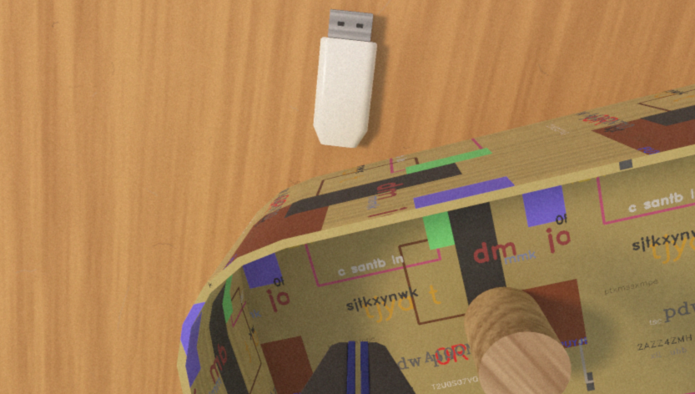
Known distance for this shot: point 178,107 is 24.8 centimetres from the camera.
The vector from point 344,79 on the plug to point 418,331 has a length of 12.8 centimetres.
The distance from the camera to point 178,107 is 24.8 centimetres.
